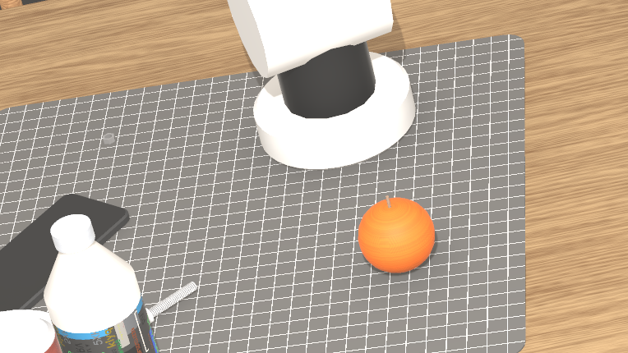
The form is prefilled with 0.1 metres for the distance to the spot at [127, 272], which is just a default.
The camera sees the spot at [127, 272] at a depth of 2.1 metres.
